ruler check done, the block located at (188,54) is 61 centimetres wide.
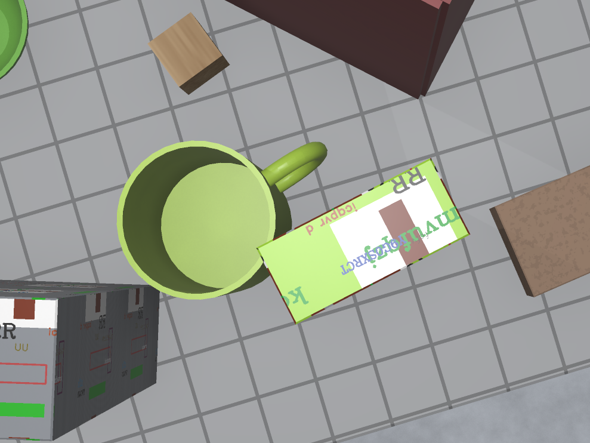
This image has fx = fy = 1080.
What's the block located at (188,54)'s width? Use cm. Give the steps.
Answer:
61 centimetres can't be right, so I'll go by the picture.
Distance from the camera: about 63.4 cm
Edge pixels: (166, 70), (210, 38)
Span in pixels = sqrt((210 - 166)^2 + (70 - 38)^2) = 54 px
Physical span = distance from the camera * span in pixels / focal length = 63.4 * 54 / 1080 = 3.2 cm
